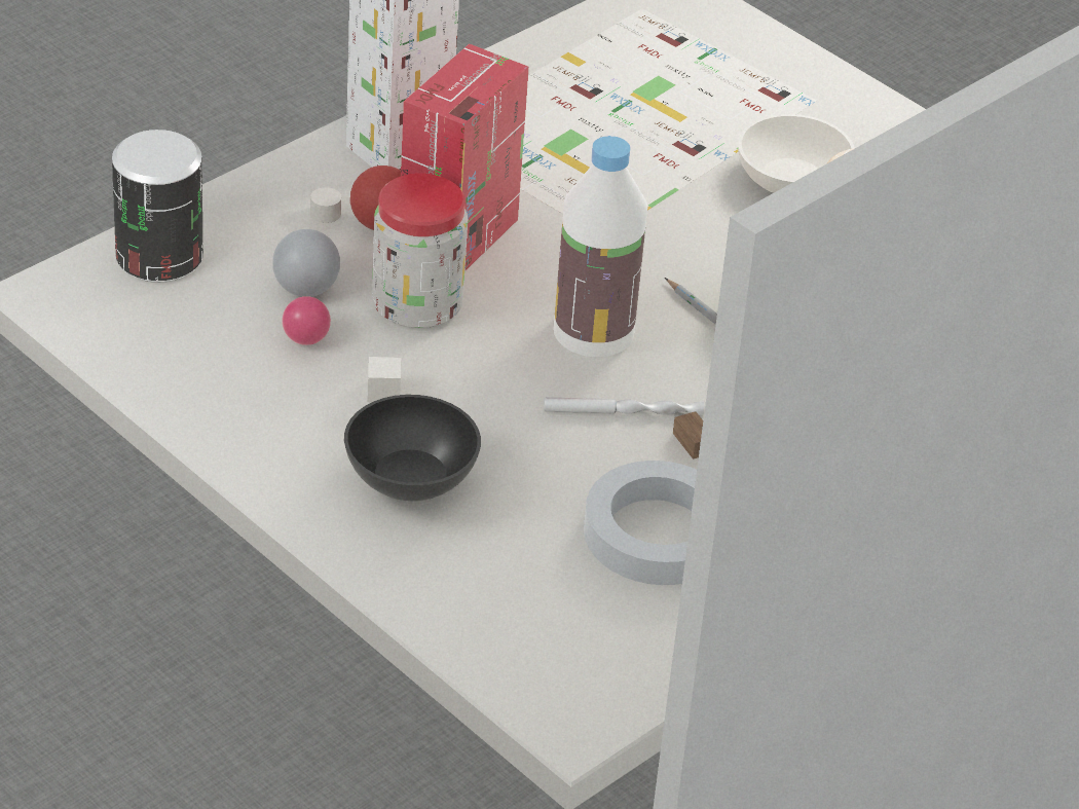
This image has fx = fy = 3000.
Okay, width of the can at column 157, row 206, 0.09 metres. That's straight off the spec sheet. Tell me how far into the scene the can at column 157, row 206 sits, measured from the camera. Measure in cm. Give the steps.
Real size = 9.0 cm (given)
Endpoints: (115, 206), (202, 205)
Size in pixels = √((202 − 115)² + (206 − 205)²) = 87 px
Depth = focal length × real size ÷ size in pixels = 3000 × 9.0 ÷ 87 = 310.3 cm
